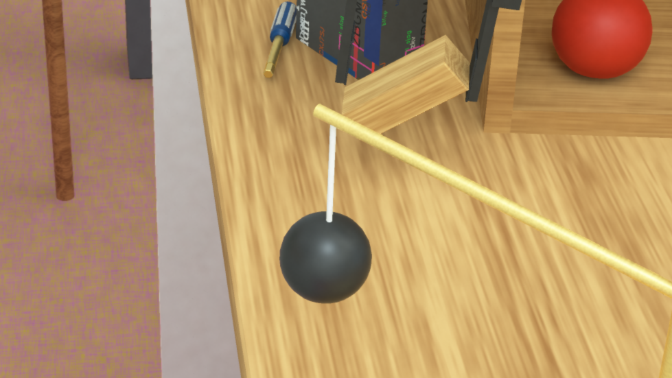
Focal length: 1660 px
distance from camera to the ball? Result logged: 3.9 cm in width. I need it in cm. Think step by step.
Actual size = 3.9 cm (given)
Edge pixels: (279, 257), (371, 257)
Size in the image = 371 - 279 = 92 px
Distance from the camera = focal length × actual size / size in the image = 1660 × 3.9 / 92 = 70.4 cm
